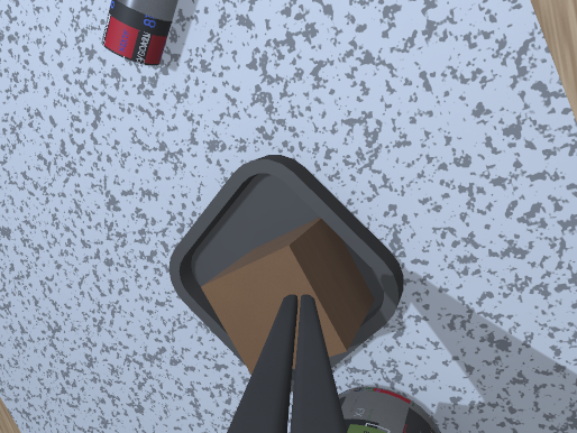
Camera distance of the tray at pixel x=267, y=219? 9.1 inches.
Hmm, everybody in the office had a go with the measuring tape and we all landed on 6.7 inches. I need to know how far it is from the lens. 6.7 inches.
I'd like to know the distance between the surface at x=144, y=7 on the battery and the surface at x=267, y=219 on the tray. 3.1 inches.
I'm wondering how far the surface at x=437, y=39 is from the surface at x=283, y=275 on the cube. 3.2 inches.
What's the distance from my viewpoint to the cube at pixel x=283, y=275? 5.2 inches.
